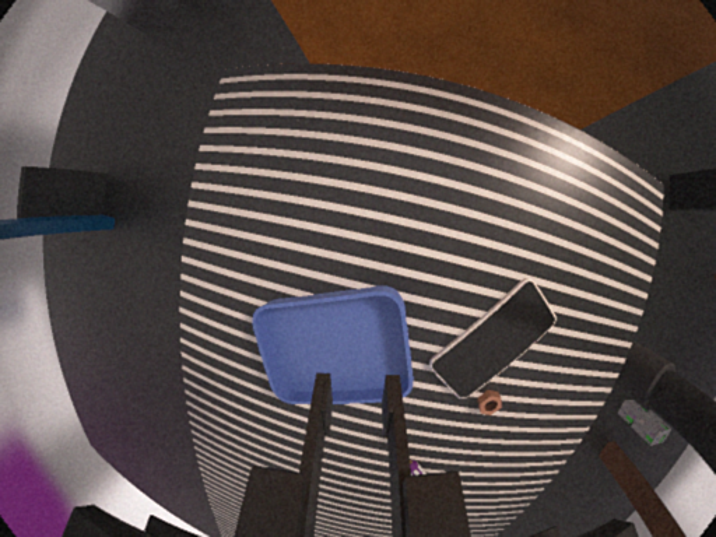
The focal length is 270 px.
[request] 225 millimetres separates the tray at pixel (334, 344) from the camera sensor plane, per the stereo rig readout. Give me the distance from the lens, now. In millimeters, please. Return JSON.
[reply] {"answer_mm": 225}
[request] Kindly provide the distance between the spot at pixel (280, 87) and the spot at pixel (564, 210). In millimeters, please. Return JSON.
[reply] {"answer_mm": 275}
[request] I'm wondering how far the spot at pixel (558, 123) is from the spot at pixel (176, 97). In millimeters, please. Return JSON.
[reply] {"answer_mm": 1604}
